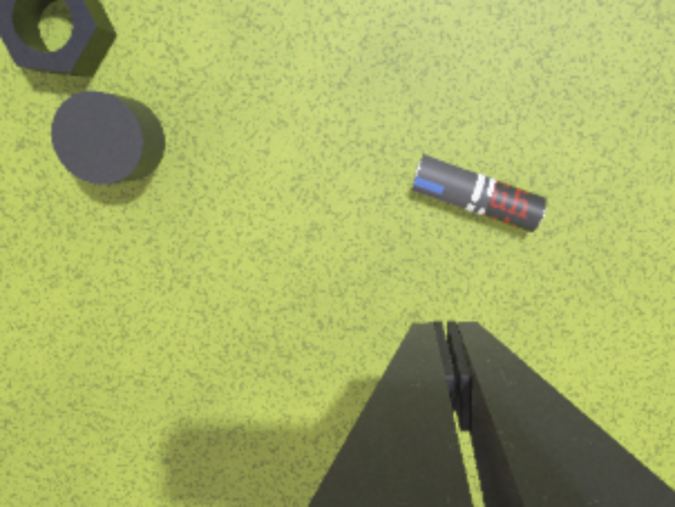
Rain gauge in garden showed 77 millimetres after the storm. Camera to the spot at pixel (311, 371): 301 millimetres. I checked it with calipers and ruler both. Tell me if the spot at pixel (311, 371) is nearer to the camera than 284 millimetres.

no

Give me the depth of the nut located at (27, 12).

277 millimetres

